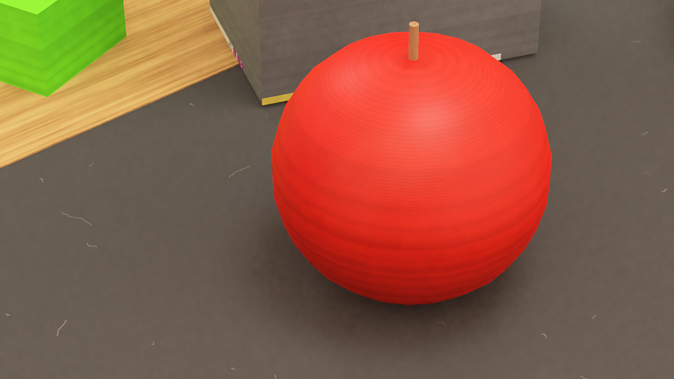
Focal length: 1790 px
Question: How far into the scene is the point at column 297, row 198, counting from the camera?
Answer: 46.2 cm.

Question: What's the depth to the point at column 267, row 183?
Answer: 53.6 cm.

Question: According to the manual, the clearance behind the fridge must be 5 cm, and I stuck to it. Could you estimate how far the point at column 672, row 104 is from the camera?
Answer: 56.9 cm.

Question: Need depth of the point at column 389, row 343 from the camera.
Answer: 47.7 cm.

